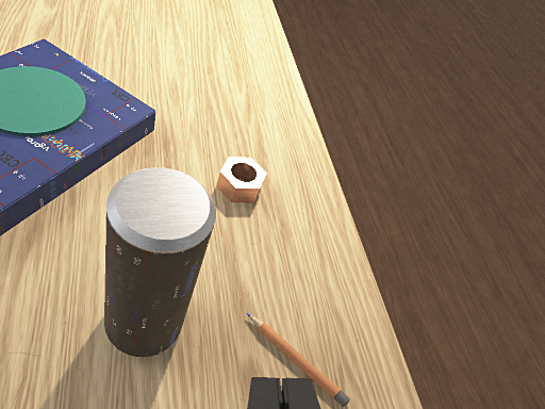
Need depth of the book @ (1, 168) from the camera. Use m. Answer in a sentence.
I'd say 0.329 meters.
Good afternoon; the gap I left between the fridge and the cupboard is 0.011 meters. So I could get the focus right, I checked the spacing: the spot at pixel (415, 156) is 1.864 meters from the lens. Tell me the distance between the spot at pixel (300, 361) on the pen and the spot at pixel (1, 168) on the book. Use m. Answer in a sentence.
I get 0.263 meters.
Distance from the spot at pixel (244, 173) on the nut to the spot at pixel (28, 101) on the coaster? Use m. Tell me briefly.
Straight line: 0.197 meters.
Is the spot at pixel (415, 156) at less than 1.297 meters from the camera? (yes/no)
no
